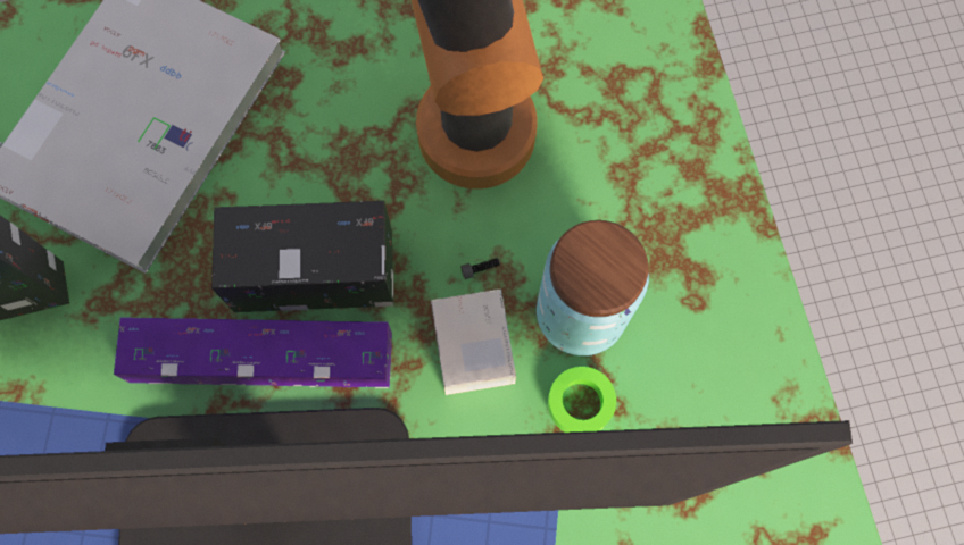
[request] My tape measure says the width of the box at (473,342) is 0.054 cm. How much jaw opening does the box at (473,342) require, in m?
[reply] That 0.054 cm doesn't fit this picture. I'd estimate 0.054 m.
